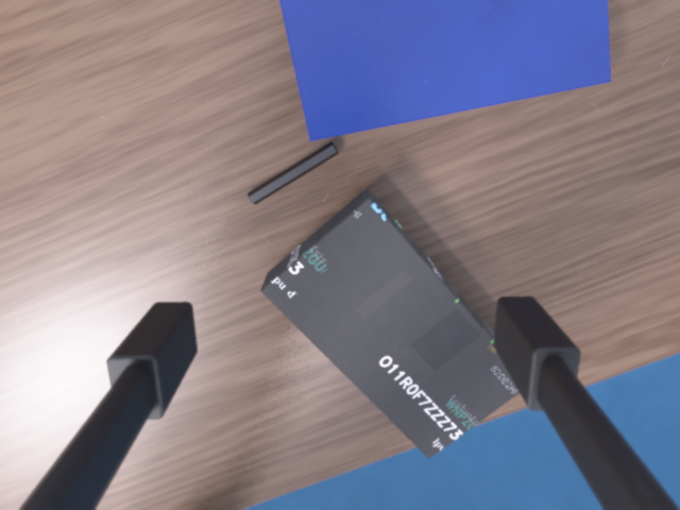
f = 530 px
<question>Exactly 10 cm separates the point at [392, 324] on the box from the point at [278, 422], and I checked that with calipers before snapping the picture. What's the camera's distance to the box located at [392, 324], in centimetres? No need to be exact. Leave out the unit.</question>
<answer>26</answer>
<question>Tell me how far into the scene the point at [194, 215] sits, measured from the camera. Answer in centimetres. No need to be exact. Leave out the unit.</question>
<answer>27</answer>
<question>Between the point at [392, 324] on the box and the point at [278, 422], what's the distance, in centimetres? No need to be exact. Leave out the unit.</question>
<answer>10</answer>
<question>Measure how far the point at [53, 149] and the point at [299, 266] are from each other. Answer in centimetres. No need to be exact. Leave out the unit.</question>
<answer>13</answer>
